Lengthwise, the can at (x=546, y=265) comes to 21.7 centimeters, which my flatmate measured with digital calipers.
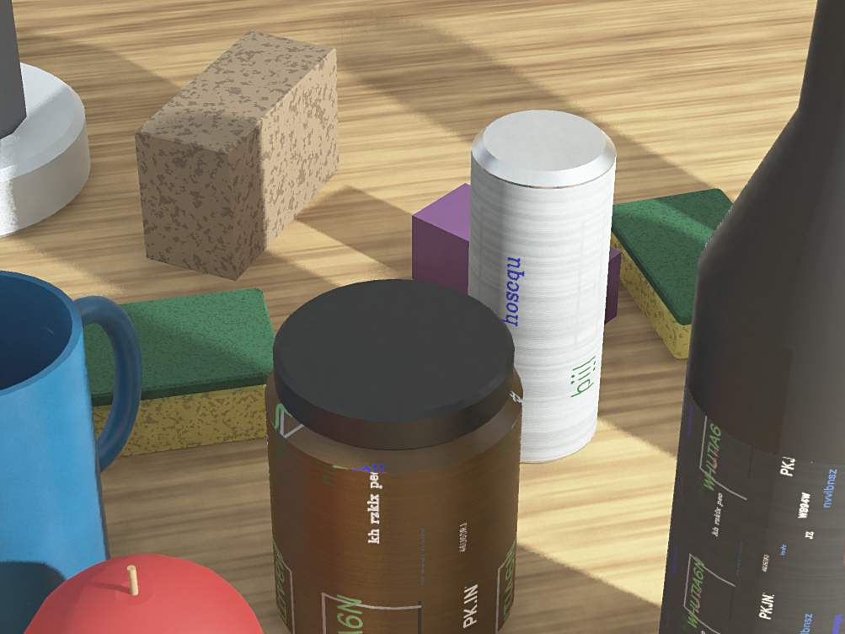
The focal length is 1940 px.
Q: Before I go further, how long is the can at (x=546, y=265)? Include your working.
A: Real span = 21.7 cm (from the question)
There's nothing to calculate: the length is 21.7 cm.
